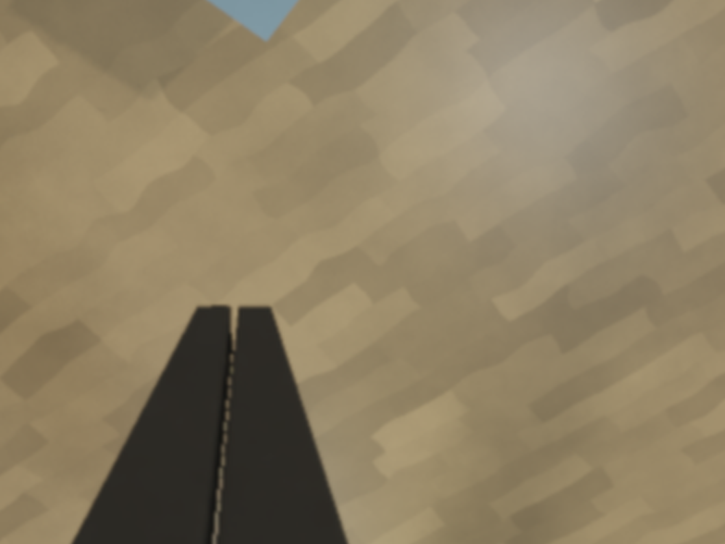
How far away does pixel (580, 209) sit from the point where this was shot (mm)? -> Roughly 349mm
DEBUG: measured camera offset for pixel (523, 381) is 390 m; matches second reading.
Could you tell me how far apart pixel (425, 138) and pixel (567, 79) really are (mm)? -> Roughly 50mm
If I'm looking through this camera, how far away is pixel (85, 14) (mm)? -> Roughly 299mm
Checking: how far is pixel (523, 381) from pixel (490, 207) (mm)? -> Roughly 83mm
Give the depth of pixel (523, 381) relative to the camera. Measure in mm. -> It looks closer to 392mm, so I'd double-check that 390 m.
